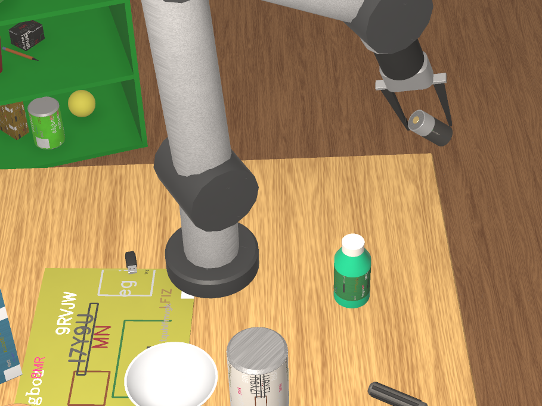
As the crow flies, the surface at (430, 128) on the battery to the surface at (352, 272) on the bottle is 0.28 meters.
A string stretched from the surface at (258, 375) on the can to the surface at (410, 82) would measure 0.46 meters.
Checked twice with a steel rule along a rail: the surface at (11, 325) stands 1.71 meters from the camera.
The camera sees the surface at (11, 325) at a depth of 1.71 meters.
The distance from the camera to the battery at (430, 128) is 1.82 meters.
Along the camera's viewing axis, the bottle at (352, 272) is 1.67 meters out.
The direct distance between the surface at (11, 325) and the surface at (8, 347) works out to 0.11 meters.
